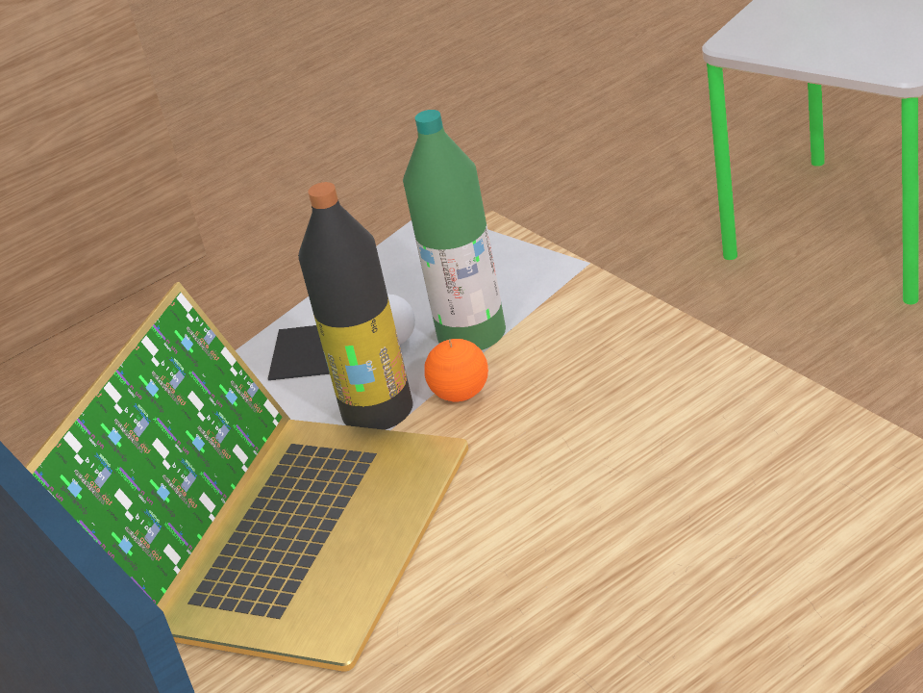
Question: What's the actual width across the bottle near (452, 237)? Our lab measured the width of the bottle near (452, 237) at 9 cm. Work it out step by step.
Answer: Actual size = 9.0 cm (from the question)
There's nothing to calculate: the width is 9.0 cm.
